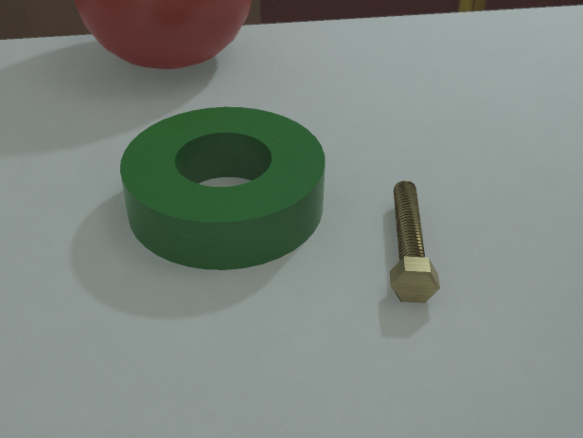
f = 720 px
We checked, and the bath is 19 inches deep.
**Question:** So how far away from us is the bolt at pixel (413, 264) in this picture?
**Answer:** ~8.2 inches

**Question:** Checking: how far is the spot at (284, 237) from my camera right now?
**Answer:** ~8.8 inches

